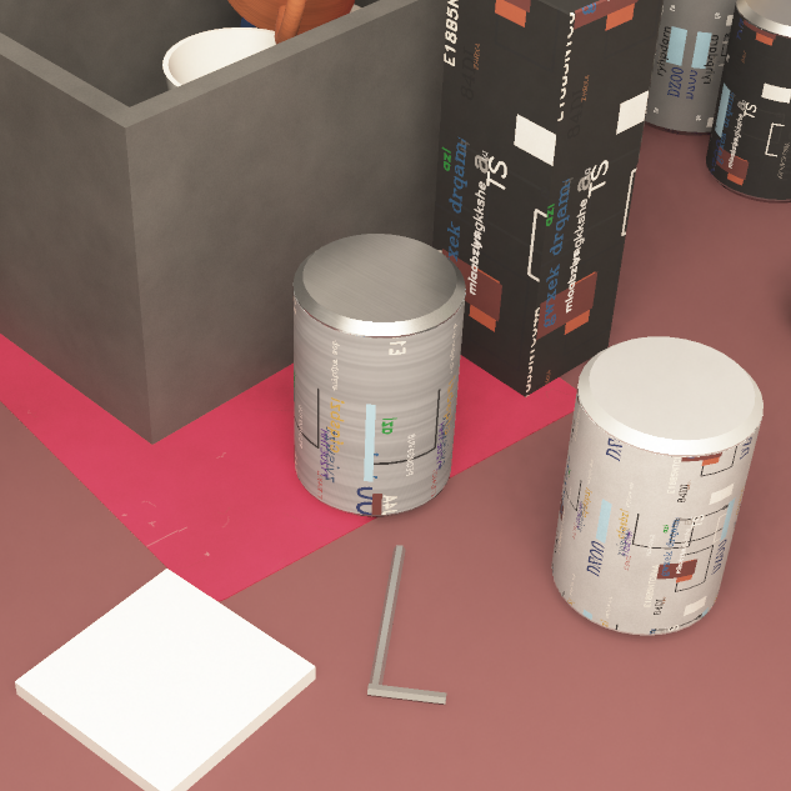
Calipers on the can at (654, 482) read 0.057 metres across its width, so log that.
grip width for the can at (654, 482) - 0.057 metres
